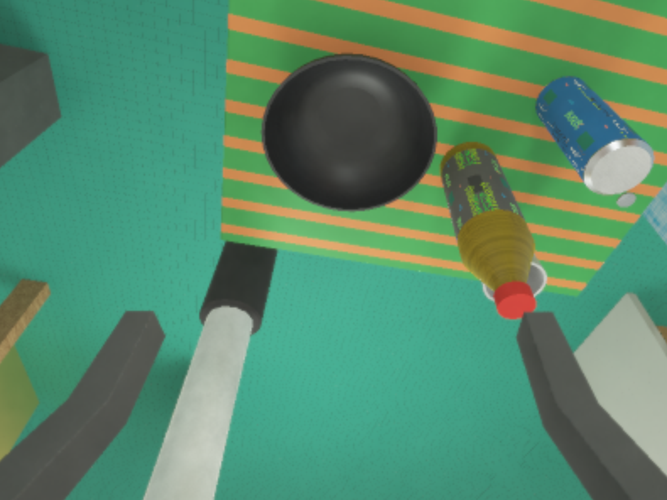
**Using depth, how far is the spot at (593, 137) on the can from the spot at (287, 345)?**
I'd say 209.1 cm.

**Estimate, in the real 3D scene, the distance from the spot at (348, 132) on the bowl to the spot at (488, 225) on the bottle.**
Roughly 18.3 cm.

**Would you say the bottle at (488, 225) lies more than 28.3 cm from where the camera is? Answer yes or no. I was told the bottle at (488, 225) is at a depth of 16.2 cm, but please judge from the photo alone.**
Yes.

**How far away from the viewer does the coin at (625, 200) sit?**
Depth: 50.2 cm.

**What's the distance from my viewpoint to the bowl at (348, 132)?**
About 46 cm from the camera.

